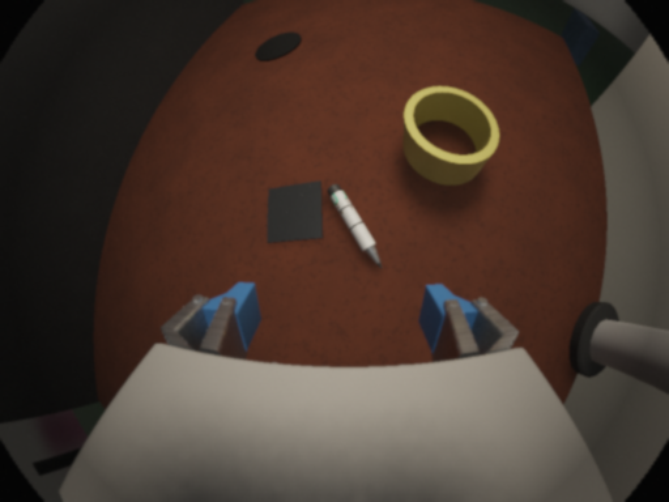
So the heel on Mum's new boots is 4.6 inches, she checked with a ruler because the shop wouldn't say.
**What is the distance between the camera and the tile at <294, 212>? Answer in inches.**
9.6

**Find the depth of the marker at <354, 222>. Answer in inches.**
8.6

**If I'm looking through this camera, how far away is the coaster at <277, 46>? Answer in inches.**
11.7

